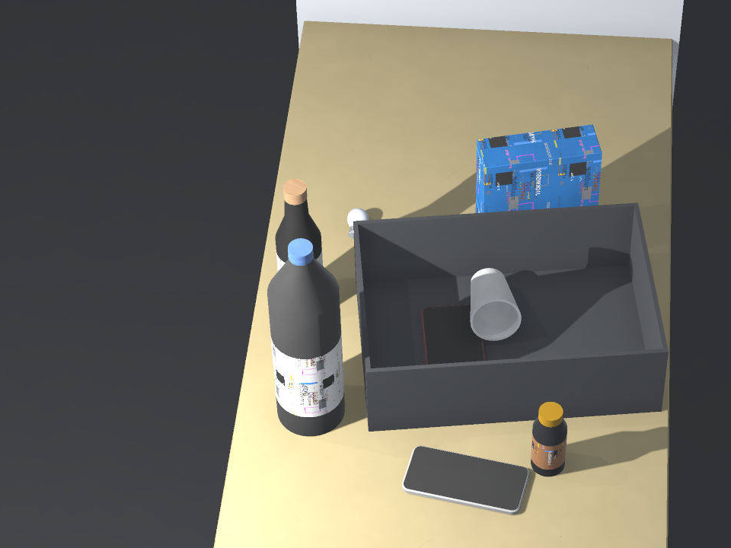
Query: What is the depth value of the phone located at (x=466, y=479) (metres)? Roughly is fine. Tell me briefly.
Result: Estimated at 2.9 metres.
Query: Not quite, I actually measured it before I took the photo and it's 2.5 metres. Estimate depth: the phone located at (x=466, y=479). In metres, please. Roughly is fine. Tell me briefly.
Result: 2.5 metres.
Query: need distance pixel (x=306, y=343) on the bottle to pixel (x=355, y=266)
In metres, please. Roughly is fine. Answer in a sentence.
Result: I get 0.2 metres.
